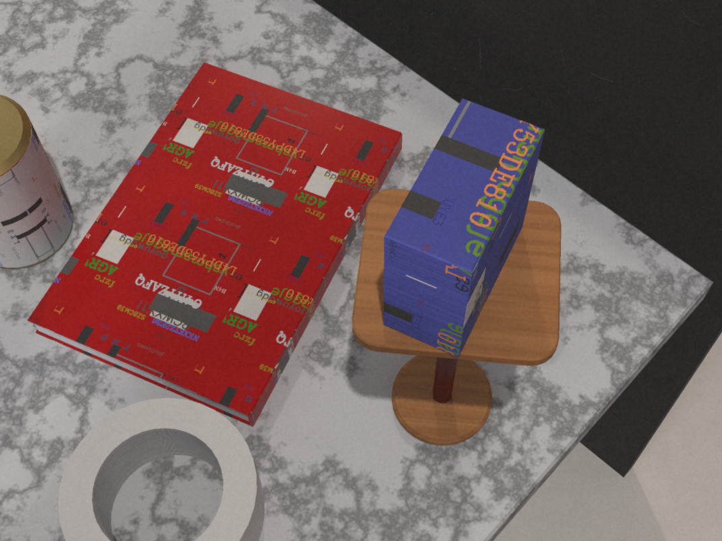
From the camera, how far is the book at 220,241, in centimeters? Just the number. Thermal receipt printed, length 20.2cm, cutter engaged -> 71.5
